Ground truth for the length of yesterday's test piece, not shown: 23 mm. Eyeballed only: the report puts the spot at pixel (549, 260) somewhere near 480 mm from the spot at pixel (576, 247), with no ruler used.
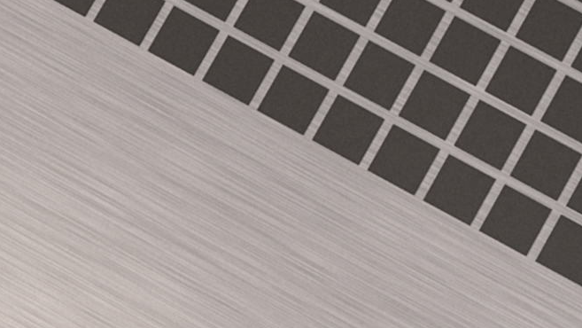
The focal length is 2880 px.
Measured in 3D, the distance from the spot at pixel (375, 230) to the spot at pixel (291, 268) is 27 mm.
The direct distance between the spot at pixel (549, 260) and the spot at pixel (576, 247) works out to 9 mm.
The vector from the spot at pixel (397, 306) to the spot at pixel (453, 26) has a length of 86 mm.
